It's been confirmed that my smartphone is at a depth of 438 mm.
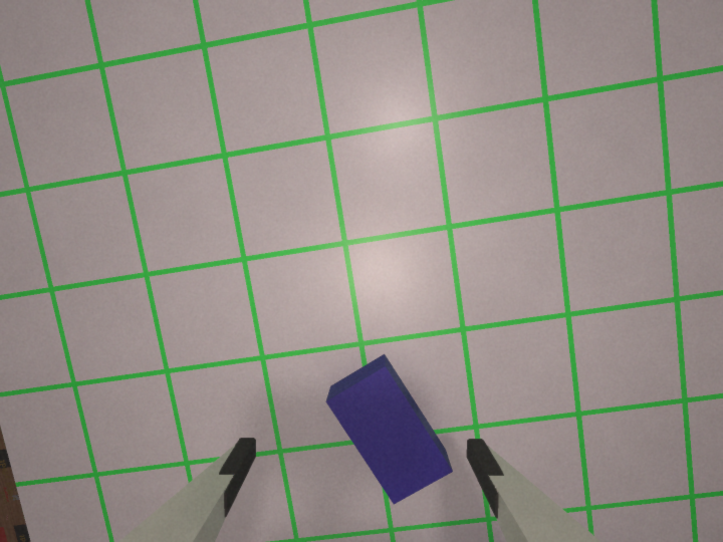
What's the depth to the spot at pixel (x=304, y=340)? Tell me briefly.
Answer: The camera is separated from the spot at pixel (x=304, y=340) by 202 mm.
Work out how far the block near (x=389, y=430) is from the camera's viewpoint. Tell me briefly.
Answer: Seen from the camera, the block near (x=389, y=430) lies at a depth of 184 mm.
